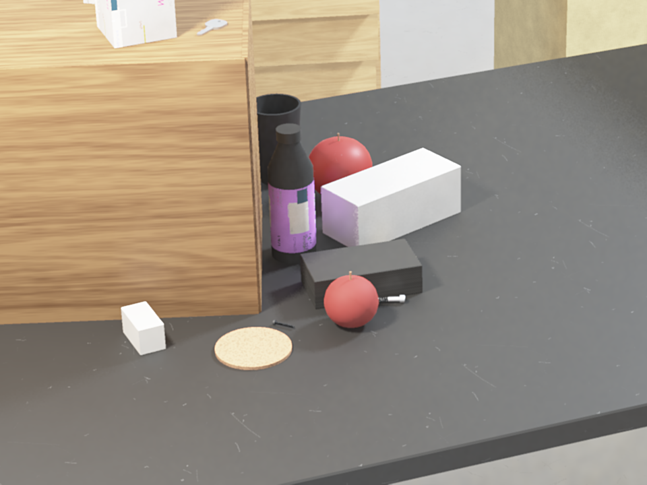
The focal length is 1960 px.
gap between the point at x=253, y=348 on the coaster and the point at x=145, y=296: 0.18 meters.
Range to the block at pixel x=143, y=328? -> roughly 2.58 meters
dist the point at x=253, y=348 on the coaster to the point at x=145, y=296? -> 0.18 meters
